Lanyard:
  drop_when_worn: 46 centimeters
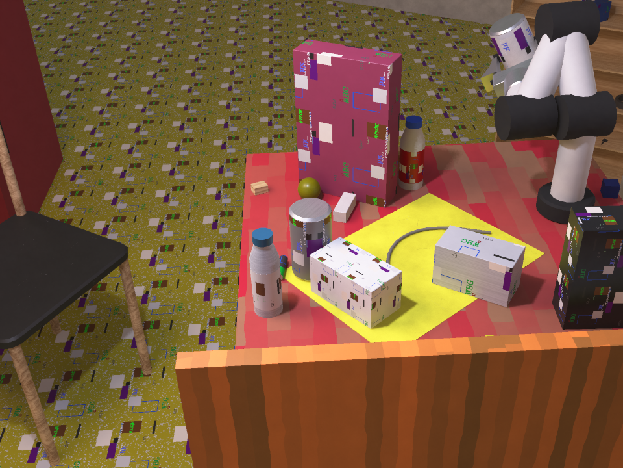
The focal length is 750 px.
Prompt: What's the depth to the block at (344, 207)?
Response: about 134.1 centimeters

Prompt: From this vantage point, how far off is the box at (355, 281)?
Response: about 108.9 centimeters

